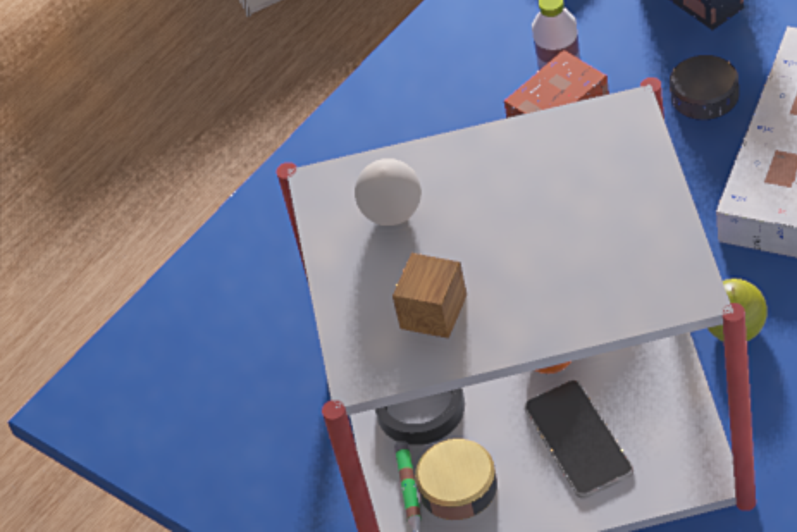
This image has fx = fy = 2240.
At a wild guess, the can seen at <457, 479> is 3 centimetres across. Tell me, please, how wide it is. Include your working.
Distance from the camera ≈ 236.7 cm
Edges: (415, 479), (496, 479)
Size in the image = 496 − 415 = 81 px
Real size = distance from the camera × size in the image ÷ focal length = 236.7 × 81 ÷ 2240 = 8.6 cm
